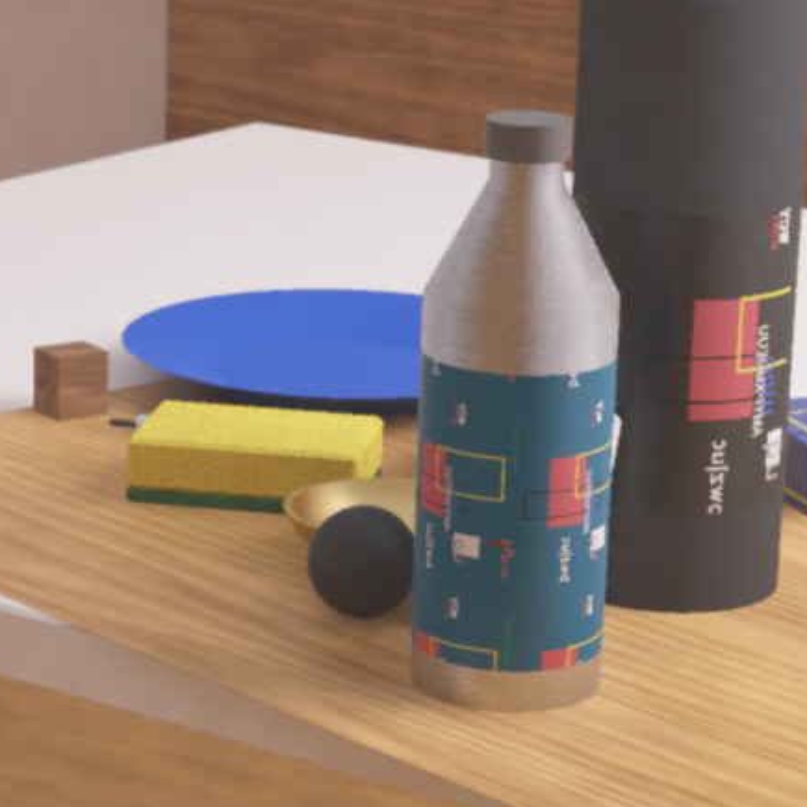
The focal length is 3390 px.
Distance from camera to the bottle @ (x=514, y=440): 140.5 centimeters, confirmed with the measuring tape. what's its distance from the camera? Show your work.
Distance = 140.5 cm (given)
So the depth is 140.5 cm.
